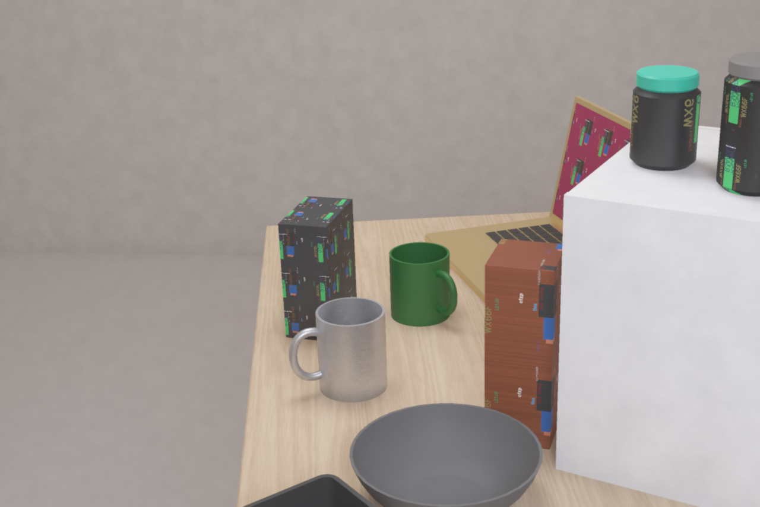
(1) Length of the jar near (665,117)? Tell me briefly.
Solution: 10.4 centimeters, roughly.
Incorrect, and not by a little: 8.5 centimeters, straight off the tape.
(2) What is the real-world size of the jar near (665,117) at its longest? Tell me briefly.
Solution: 8.5 centimeters.
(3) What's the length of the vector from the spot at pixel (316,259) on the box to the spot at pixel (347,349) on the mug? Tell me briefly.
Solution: Straight line: 14.4 centimeters.
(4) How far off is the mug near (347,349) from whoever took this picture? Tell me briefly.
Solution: It's 104.3 centimeters away.
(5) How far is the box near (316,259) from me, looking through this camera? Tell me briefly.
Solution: Depth: 115.4 centimeters.
